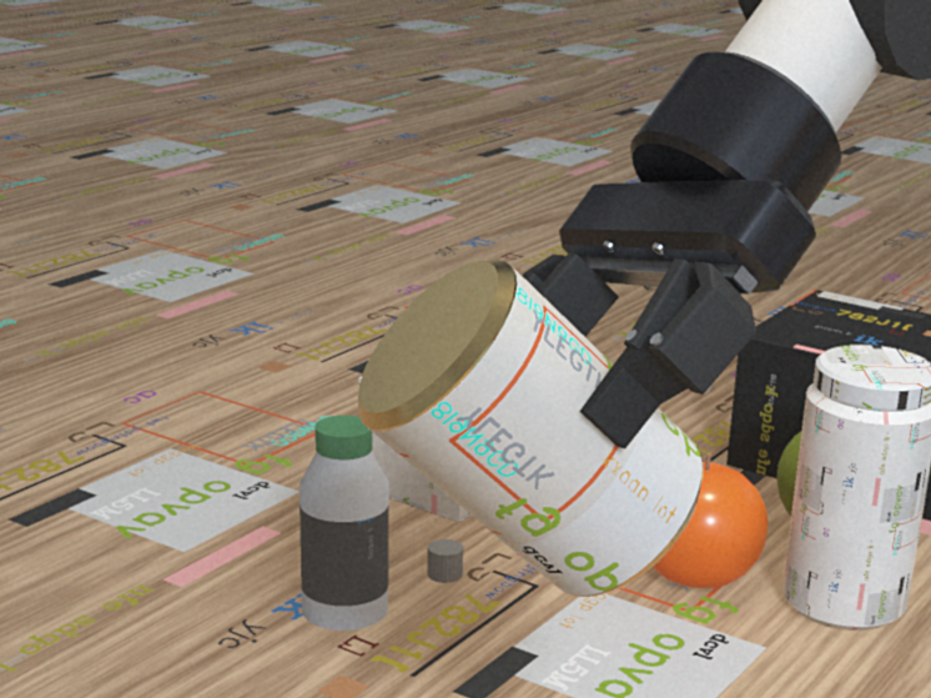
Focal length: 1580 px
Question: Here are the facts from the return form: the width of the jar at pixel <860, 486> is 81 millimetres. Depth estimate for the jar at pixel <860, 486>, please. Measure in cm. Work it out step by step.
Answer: True size ≈ 8.1 cm (as stated)
Opposite edges: (797, 477), (923, 498)
Size in pixels = √((923 − 797)² + (498 − 477)²) = 128 px
Depth = focal length × true size / size in pixels = 1580 × 8.1 / 128 = 100.0 cm
